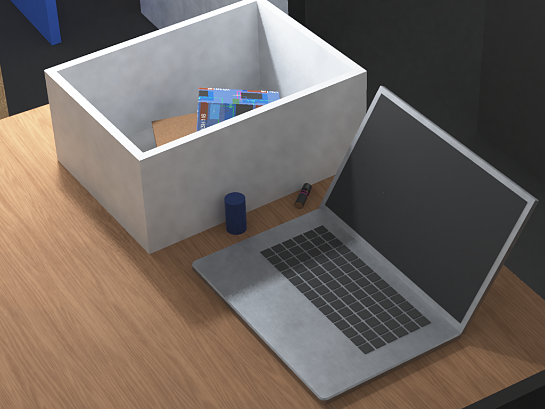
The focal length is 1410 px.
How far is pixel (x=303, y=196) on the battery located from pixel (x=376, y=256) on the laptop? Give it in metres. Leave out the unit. 0.18
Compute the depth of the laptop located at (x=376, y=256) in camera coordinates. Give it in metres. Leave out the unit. 2.04
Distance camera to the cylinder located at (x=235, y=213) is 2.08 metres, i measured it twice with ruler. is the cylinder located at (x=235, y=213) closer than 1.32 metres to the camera no
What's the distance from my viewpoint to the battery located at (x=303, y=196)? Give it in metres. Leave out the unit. 2.15
